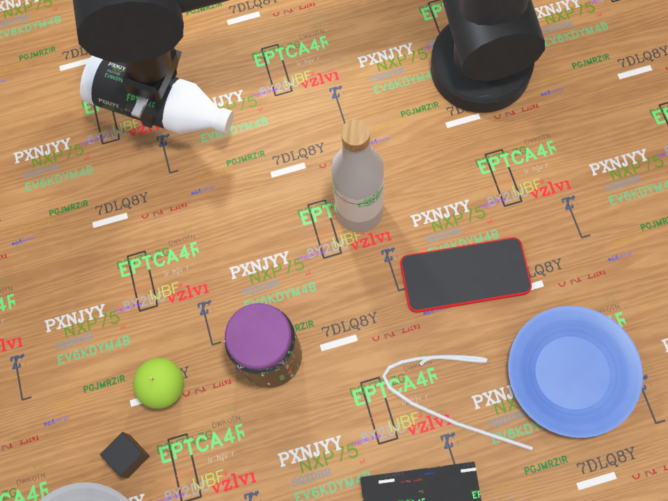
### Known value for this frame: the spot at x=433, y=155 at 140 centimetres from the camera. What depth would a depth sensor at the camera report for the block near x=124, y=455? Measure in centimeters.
123.3 centimetres

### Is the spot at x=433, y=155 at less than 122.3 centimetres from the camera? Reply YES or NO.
NO

